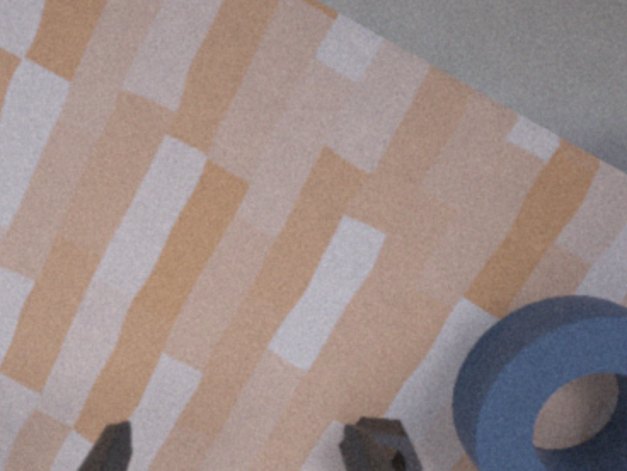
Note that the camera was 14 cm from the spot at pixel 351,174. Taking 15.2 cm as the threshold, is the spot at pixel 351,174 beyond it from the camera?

No.

